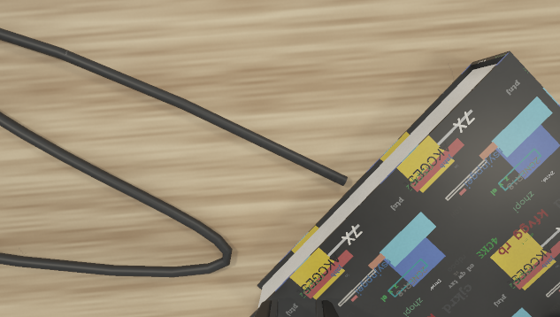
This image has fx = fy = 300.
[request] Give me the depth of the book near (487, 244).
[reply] Approximately 10 centimeters
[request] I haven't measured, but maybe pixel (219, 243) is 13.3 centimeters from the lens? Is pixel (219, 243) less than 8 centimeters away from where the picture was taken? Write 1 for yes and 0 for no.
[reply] 0
